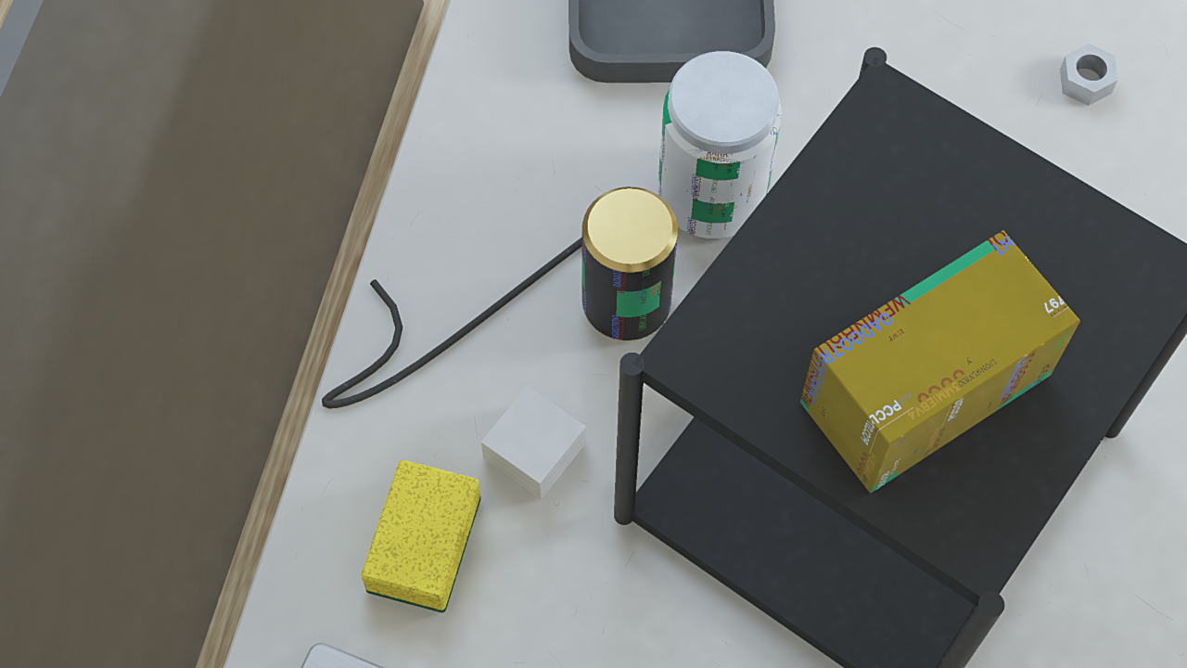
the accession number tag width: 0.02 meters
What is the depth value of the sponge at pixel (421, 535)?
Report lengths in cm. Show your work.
Real size: about 6.3 cm
Opposite edges: (378, 522), (465, 549)
Size in pixels = sqrt((465 - 378)^2 + (549 - 522)^2) = 91 px
Focal length: about 1930 px
Distance from the camera = focal length * real size / size in pixels = 1930 * 6.3 / 91 = 133.6 cm
